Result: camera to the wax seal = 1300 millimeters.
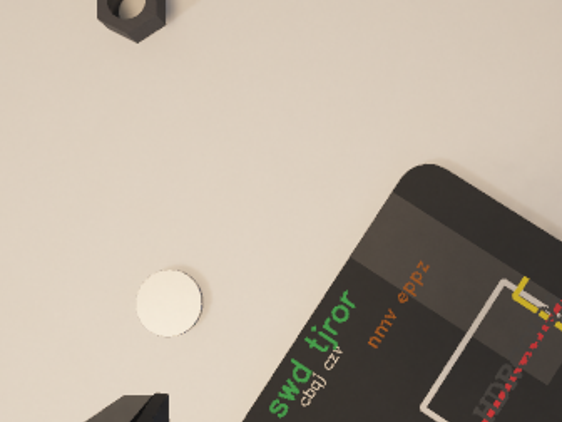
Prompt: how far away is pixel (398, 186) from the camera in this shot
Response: Depth: 266 millimeters.

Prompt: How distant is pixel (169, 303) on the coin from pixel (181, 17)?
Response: It's about 94 millimeters.

